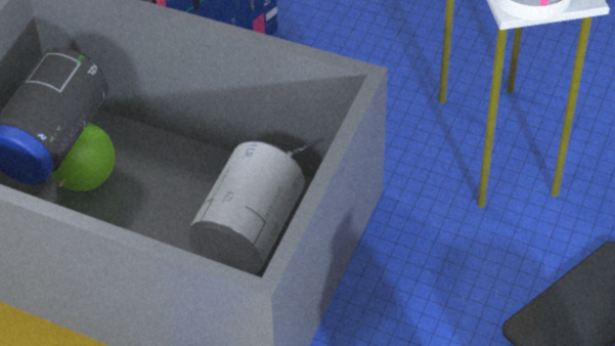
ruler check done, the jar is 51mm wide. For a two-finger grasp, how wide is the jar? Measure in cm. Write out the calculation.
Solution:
Real span = 5.1 cm (given)
No estimate is needed, so the answer is 5.1 cm.
